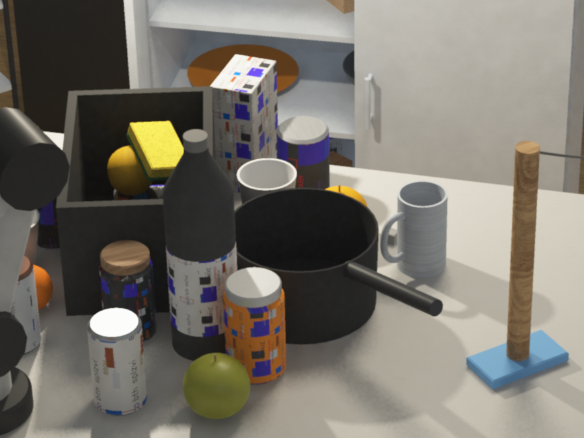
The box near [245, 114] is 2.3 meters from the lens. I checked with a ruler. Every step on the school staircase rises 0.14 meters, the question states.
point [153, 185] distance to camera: 2.27 meters.
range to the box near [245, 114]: 2.3 meters.
